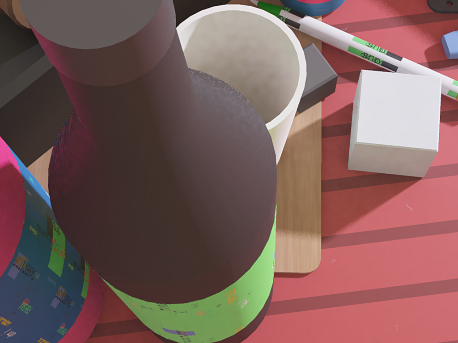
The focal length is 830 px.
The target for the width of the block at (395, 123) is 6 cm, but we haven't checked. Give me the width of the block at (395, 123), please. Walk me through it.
Distance from the camera ≈ 43.9 cm
Opposite edges: (352, 119), (439, 127)
Span in the image = √((439 − 352)² + (127 − 119)²) = 87 px
True span = distance from the camera × span in the image ÷ focal length = 43.9 × 87 ÷ 830 = 4.6 cm
